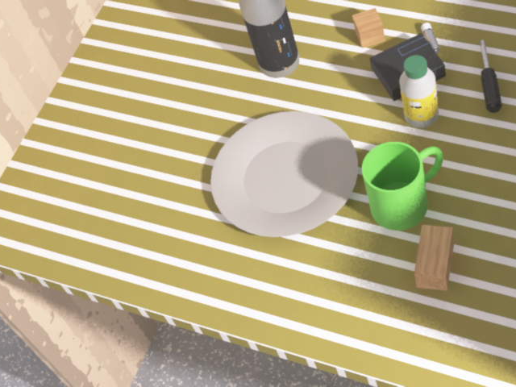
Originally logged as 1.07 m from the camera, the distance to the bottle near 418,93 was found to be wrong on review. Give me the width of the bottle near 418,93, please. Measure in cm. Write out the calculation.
Distance from the camera: about 136.8 cm
Endpoints: (401, 93), (435, 89)
Apparent size = sqrt((435 - 401)^2 + (93 - 89)^2) = 34 px
Focal length: about 1030 px
True size = distance from the camera * apparent size / focal length = 136.8 * 34 / 1030 = 4.5 cm
